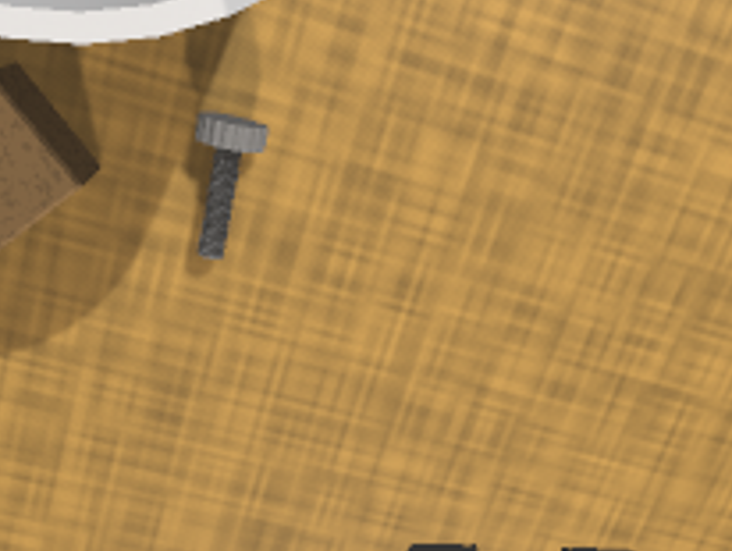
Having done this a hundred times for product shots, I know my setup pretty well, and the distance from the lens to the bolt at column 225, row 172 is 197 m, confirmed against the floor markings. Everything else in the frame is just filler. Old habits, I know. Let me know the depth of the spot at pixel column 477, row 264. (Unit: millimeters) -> about 217 mm
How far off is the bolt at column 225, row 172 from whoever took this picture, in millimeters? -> It looks closer to 197 mm, so I'd double-check that 197 m.
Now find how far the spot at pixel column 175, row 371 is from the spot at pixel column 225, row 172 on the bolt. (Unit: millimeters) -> about 50 mm
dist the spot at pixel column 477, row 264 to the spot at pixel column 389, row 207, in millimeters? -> about 24 mm
